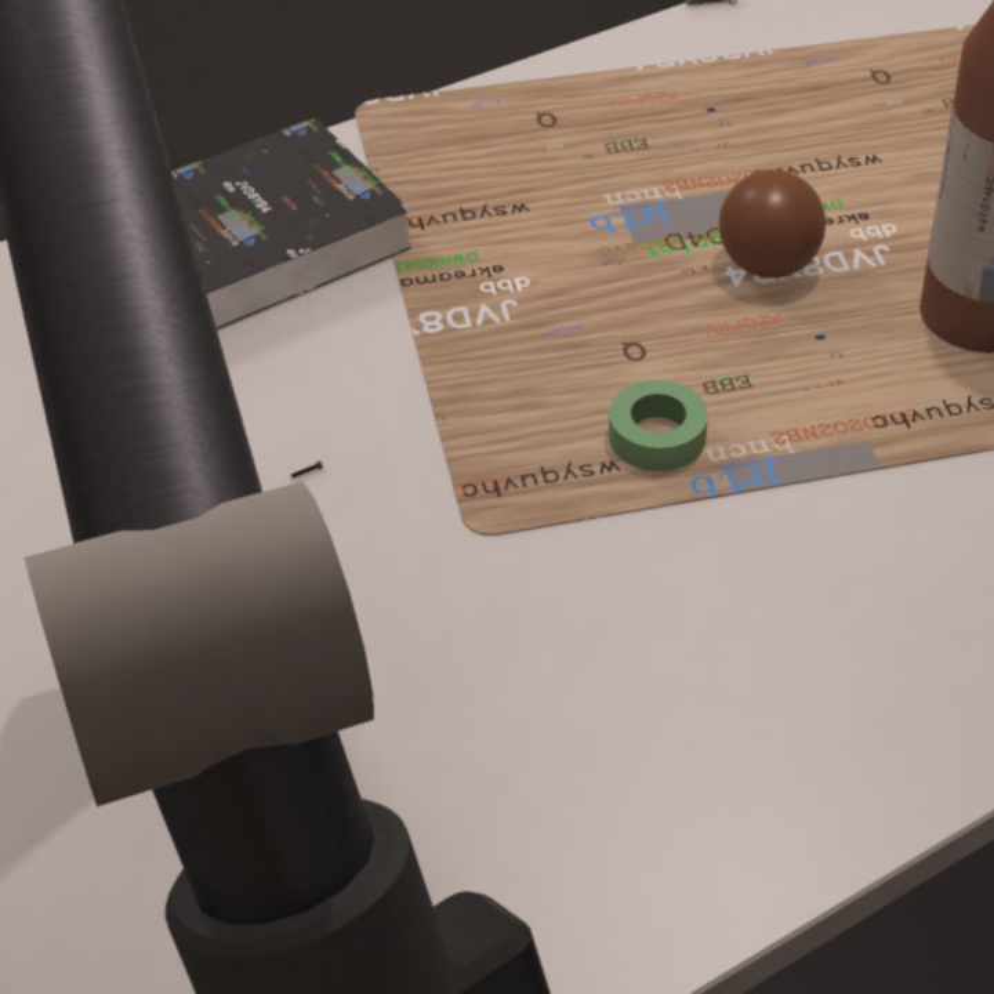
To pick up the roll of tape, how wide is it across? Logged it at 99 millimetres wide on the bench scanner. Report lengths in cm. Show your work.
Actual size ≈ 9.9 cm (given)
There's nothing to calculate: the width is 9.9 cm.
